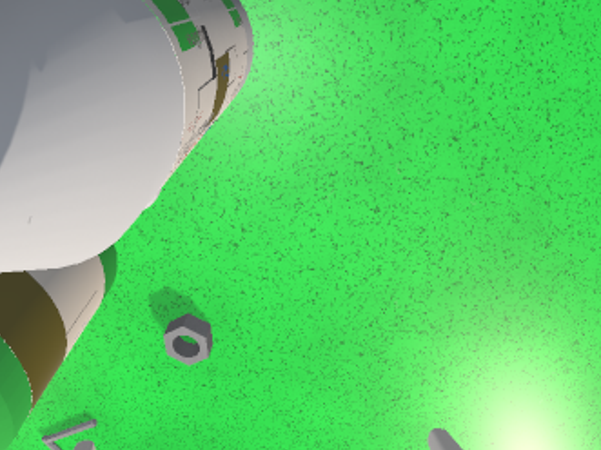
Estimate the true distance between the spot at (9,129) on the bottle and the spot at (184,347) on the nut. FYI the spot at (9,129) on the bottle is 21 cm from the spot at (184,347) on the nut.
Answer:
21 cm
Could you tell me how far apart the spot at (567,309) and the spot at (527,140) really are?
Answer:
9.1 cm
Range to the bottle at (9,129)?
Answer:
6.5 cm
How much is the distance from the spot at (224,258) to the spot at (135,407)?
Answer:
12.3 cm
